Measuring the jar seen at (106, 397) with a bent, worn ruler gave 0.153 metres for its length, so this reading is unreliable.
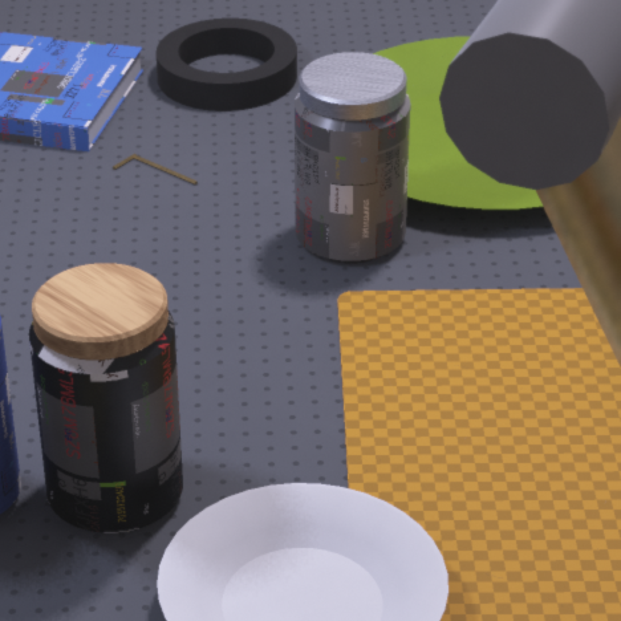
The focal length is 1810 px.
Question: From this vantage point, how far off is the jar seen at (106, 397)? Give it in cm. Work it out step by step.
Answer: Physical span: about 14.9 cm
Opposite edges: (97, 263), (114, 532)
Span in the image = sqrt((114 - 97)^2 + (532 - 263)^2) = 270 px
Depth = focal length * physical span / span in the image = 1810 * 14.9 / 270 = 99.9 cm
